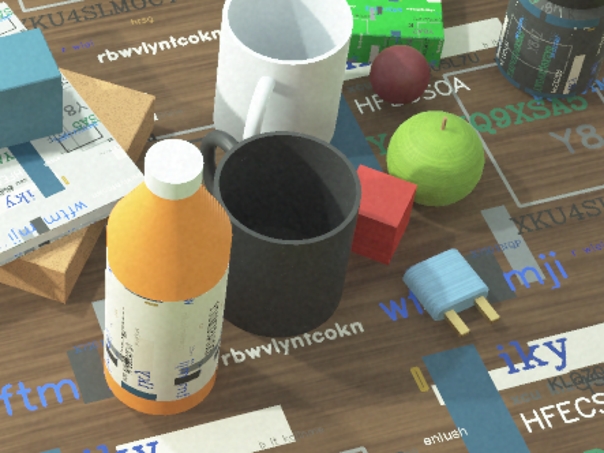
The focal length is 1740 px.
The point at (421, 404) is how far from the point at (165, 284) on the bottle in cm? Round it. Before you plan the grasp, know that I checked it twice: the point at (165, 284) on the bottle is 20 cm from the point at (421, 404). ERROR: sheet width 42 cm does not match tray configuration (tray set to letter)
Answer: That's given as 20 cm.
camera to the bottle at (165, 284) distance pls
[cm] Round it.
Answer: 91 cm.
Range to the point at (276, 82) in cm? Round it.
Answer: 107 cm.
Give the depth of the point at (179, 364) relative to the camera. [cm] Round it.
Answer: 97 cm.
